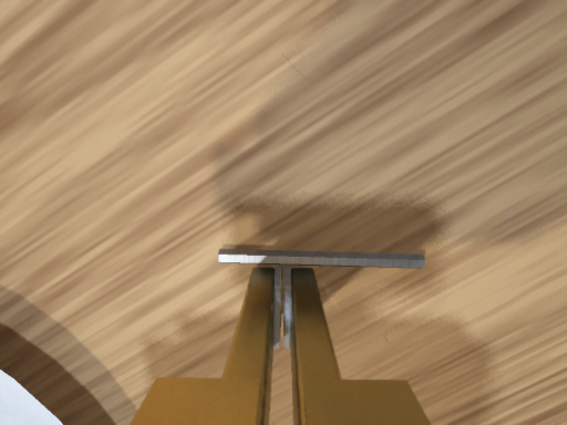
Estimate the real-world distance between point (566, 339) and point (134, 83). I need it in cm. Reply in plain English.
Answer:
The segment joining point (566, 339) and point (134, 83) has a length of 19.1cm.
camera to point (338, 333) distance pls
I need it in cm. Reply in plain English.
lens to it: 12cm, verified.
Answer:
The distance between the lens and point (338, 333) is 12cm.
